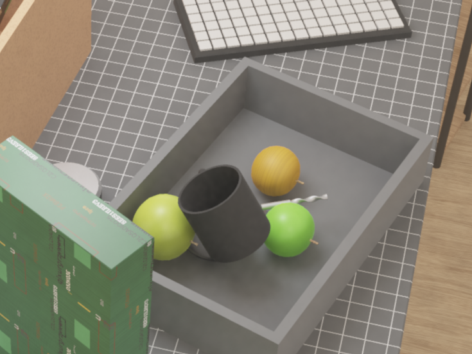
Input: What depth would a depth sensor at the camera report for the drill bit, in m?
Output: roughly 1.71 m
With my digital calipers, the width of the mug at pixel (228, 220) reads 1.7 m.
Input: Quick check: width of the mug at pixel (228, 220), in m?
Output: I think there's been a mix-up: it looks like 0.08 m, not 1.7 m.
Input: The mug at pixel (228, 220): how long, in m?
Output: roughly 0.11 m
